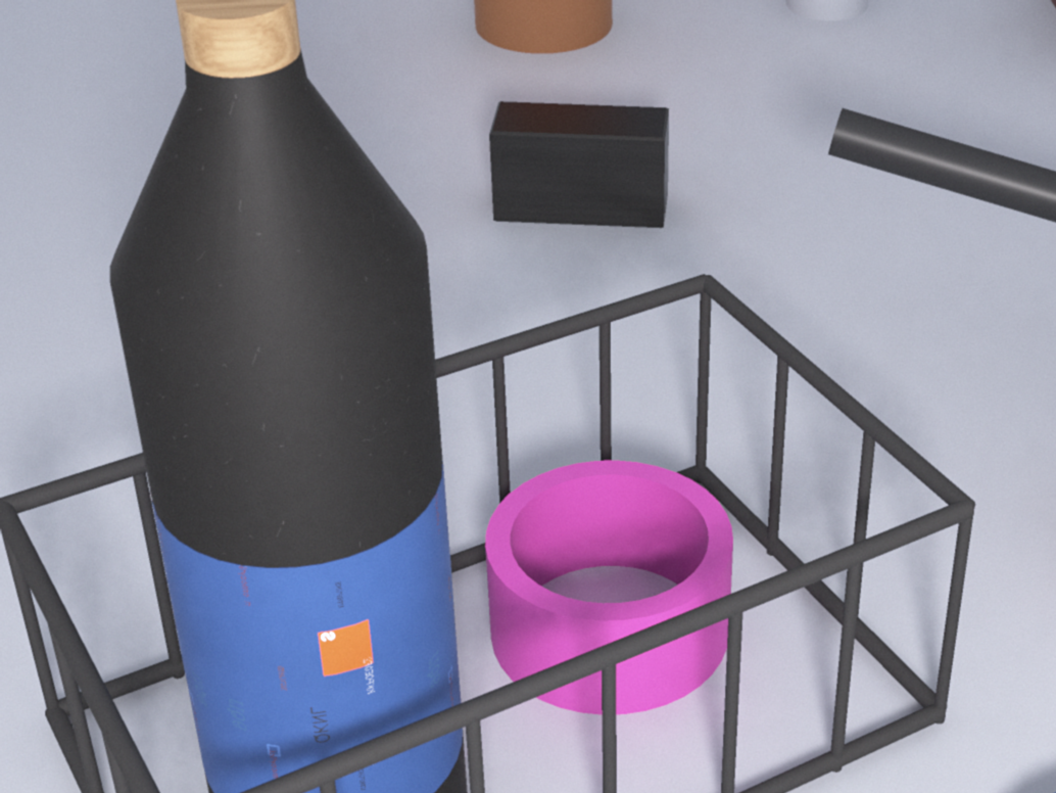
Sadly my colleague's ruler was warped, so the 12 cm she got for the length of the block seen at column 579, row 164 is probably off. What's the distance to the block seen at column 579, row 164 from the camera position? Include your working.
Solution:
True span ~ 9.2 cm
Edges: (490, 161), (667, 167)
Span in pixels = sqrt((667 - 490)**2 + (167 - 161)**2) = 177 px
Focal length ~ 1870 px
Depth = focal length * true span / span in pixels = 1870 * 9.2 / 177 = 97.2 cm
